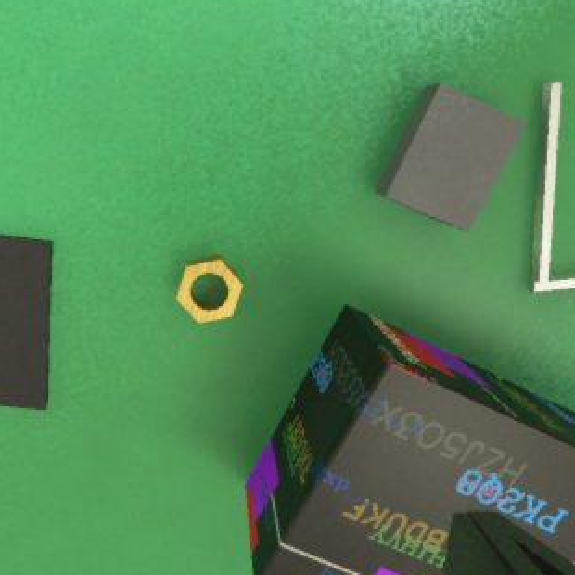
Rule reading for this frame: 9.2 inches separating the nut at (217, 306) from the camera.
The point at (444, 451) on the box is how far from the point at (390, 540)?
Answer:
approx. 1.4 inches
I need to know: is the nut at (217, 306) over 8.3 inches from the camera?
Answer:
yes
